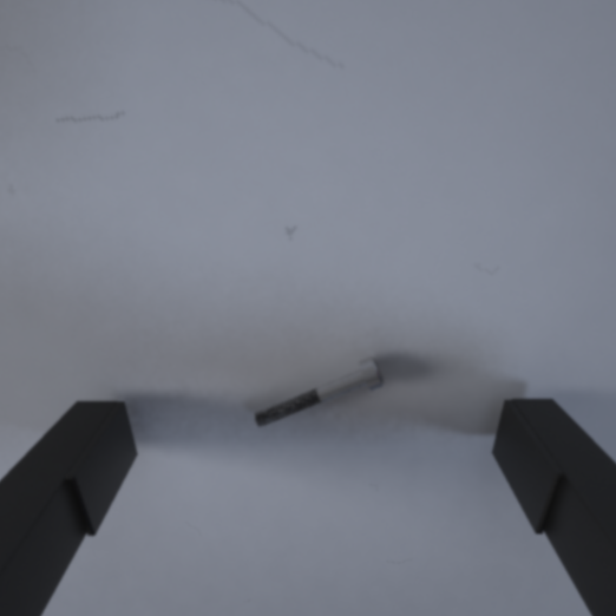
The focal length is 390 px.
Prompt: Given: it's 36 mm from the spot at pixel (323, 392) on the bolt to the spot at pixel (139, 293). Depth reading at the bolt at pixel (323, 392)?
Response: About 71 mm.

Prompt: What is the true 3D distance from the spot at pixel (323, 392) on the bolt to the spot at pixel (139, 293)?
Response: 36 mm.

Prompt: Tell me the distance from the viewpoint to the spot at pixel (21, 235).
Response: About 63 mm.

